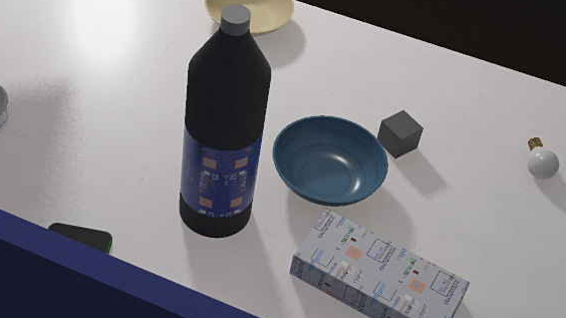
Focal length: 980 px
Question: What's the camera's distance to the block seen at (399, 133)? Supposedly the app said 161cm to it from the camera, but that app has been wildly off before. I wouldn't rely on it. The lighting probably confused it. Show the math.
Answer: True size ≈ 5.2 cm
Edges: (382, 143), (418, 124)
Size in pixels = sqrt((418 - 382)^2 + (143 - 124)^2) = 41 px
Depth = focal length * true size / size in pixels = 980 * 5.2 / 41 = 124.3 cm
